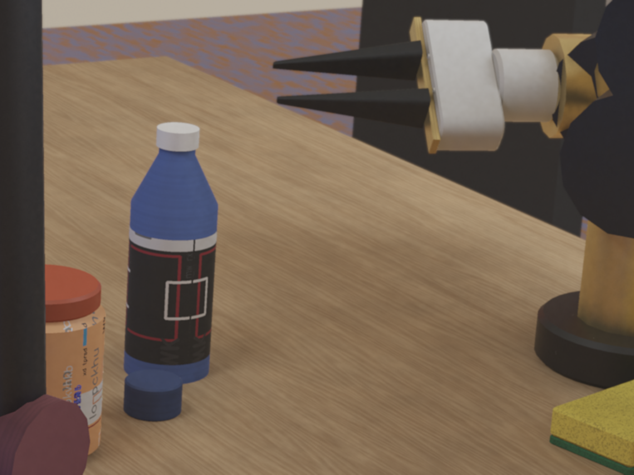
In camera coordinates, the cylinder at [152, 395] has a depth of 57.6 in.
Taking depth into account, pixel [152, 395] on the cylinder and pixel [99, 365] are 3.4 in apart.
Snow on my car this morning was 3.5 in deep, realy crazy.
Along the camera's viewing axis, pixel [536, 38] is 152.4 in out.
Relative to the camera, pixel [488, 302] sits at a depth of 69.2 in.
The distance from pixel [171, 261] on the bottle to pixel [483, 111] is 12.5 in.
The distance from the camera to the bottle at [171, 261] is 59.4 in.
